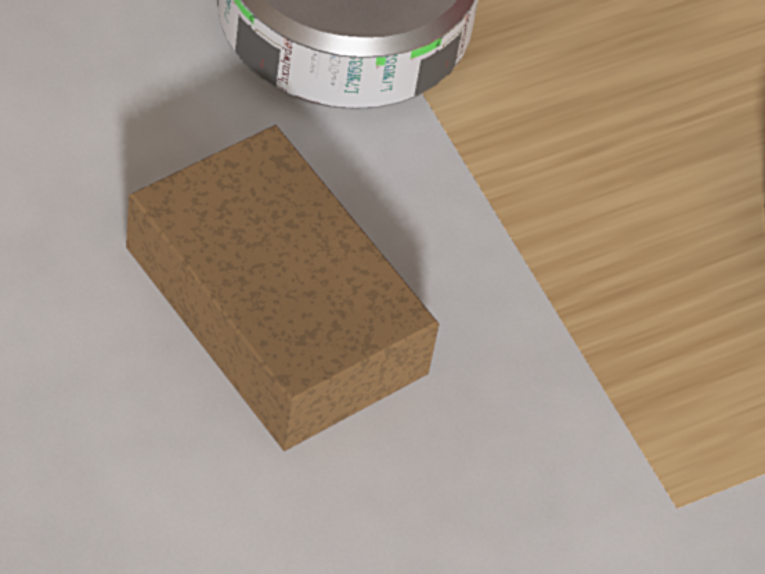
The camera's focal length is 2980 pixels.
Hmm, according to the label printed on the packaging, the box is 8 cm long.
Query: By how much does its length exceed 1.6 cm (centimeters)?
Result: 6.4
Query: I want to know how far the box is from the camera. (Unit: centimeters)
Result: 77.2
